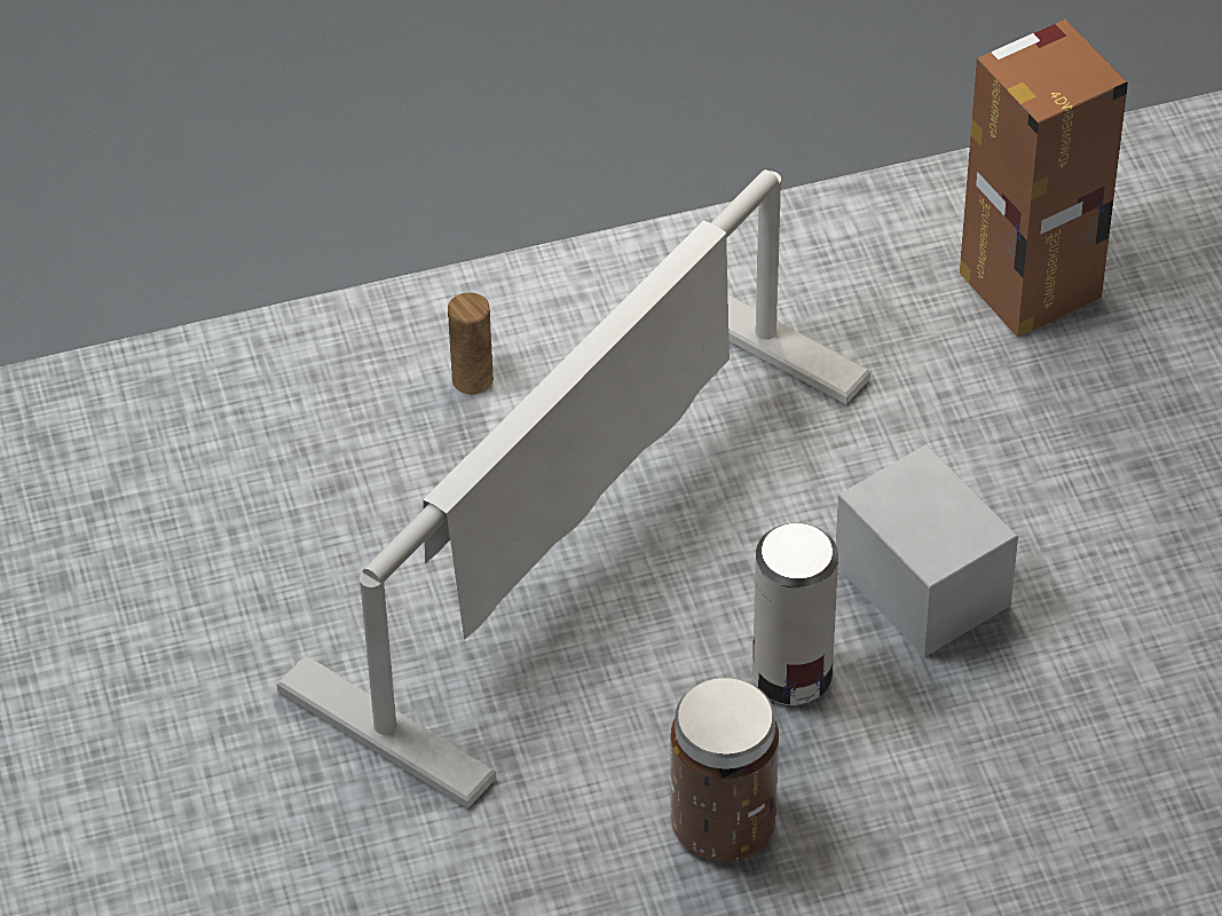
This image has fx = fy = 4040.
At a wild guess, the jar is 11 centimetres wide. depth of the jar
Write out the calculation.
Real size ≈ 6.6 cm
Opposite edges: (671, 769), (777, 769)
Size in the image = 777 − 671 = 106 px
Depth = focal length × real size ÷ size in the image = 4040 × 6.6 ÷ 106 = 251.5 cm
